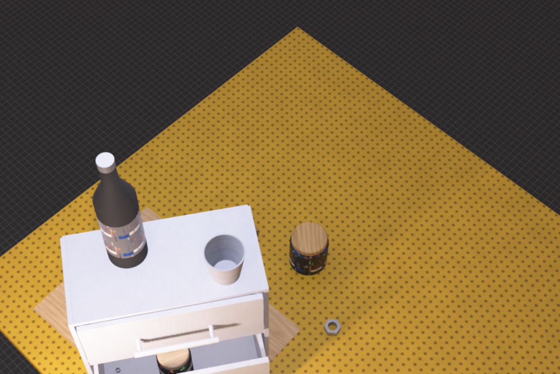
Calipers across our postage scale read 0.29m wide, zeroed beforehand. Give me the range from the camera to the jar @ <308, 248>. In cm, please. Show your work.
Physical size ≈ 8.4 cm
Edges: (289, 247), (327, 249)
Size in the image = √((327 − 289)² + (249 − 247)²) = 38 px
Focal length ≈ 950 px
Distance = focal length × physical size ÷ size in the image = 950 × 8.4 ÷ 38 = 210.0 cm
